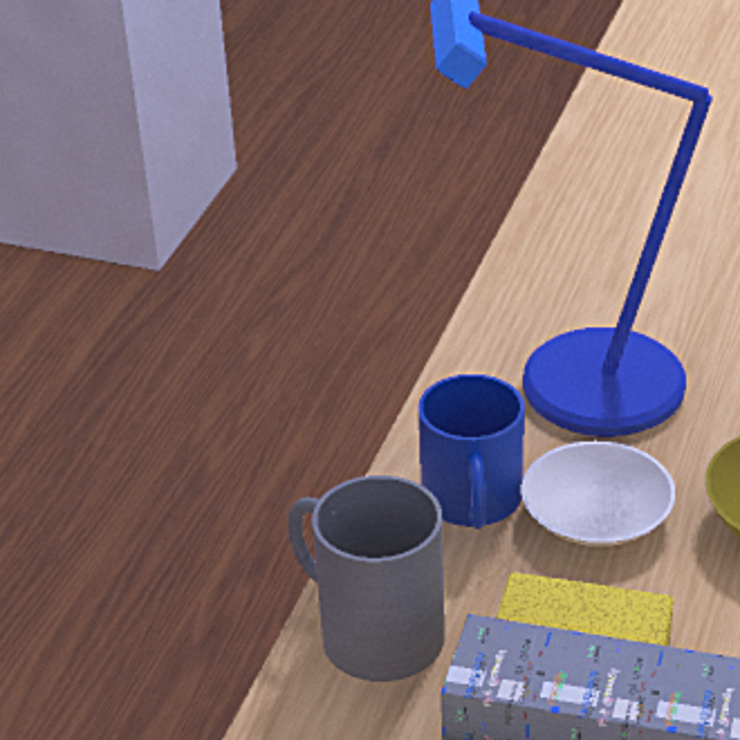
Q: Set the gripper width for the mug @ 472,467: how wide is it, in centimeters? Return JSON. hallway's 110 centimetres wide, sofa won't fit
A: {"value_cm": 7.2}
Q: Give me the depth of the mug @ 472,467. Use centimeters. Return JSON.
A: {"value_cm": 131}
